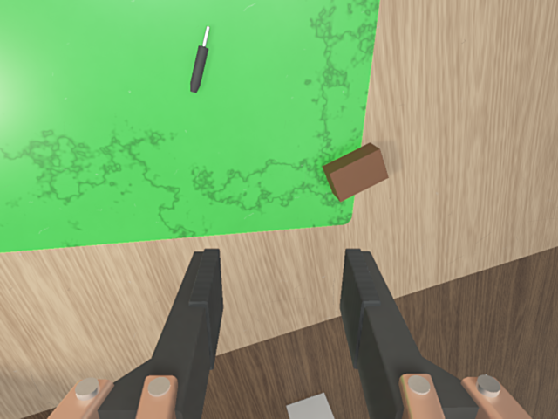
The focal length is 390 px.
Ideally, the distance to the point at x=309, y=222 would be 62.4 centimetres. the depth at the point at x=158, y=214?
I'd estimate 42.4 centimetres.
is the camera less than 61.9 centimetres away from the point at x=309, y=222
yes
